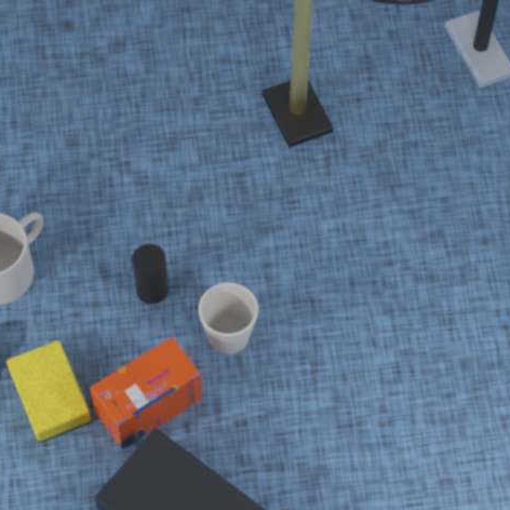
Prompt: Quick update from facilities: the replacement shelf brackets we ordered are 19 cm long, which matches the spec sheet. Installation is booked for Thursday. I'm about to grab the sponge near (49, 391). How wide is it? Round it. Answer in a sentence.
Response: The true width of the sponge near (49, 391) is 7 cm.

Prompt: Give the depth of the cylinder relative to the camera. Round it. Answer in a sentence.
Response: Seen from the camera, the cylinder lies at a depth of 194 cm.

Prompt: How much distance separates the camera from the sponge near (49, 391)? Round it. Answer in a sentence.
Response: The camera depth at the sponge near (49, 391) is 192 cm.

